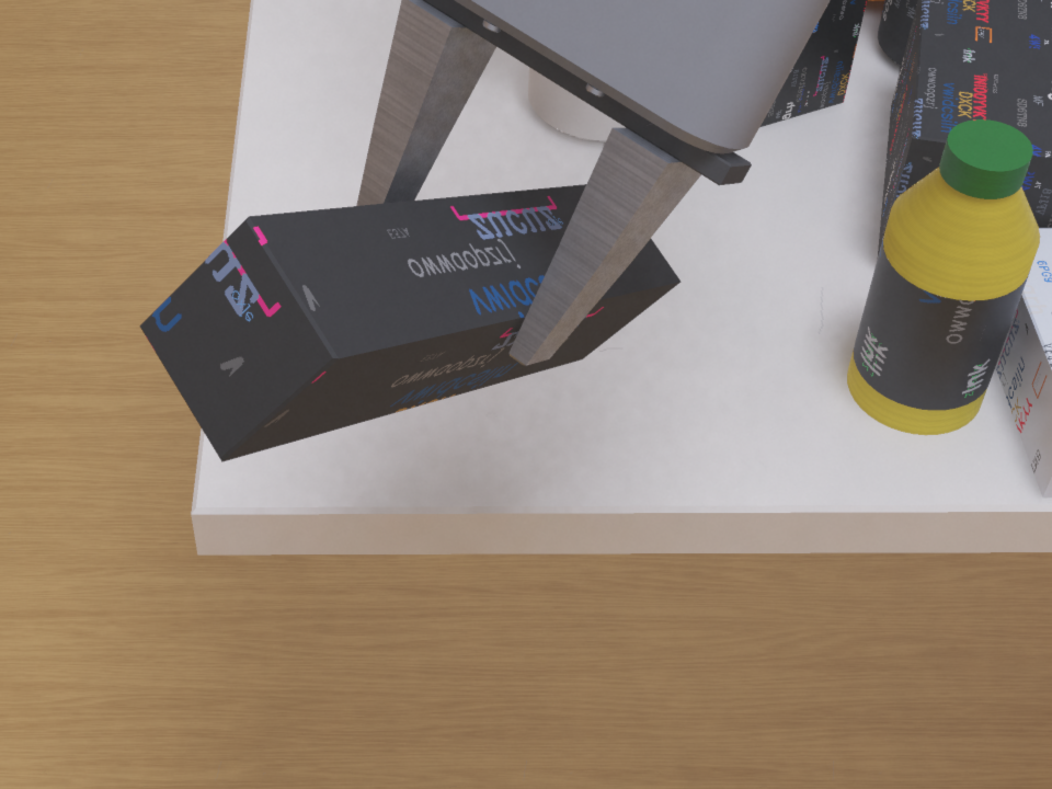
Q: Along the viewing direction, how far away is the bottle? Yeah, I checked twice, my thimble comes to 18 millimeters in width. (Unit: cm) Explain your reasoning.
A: True size ≈ 5.4 cm
Edges: (879, 252), (1018, 300)
Size in the image = √((1018 - 879)² + (300 - 252)²) = 147 px
Focal length ≈ 1650 px
Depth = focal length · true size / size in the image = 1650 · 5.4 / 147 = 60.6 cm
